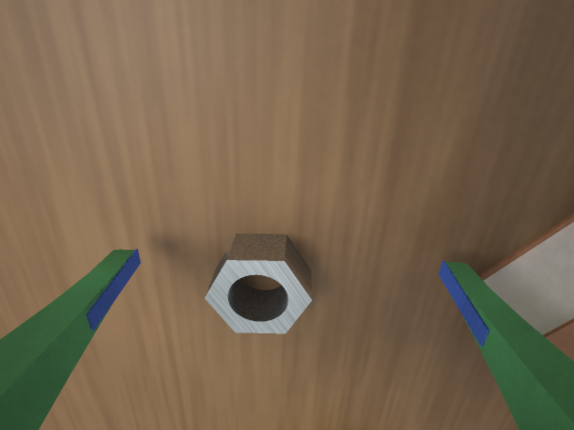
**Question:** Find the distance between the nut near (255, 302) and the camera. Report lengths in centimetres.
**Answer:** 12.9cm

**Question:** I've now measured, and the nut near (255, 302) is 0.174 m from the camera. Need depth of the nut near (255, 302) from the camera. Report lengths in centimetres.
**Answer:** 17.4cm

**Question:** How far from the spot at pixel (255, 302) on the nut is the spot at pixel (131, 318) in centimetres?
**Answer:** 7.9cm

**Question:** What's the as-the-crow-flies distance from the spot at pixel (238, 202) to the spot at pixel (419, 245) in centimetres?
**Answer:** 9.1cm

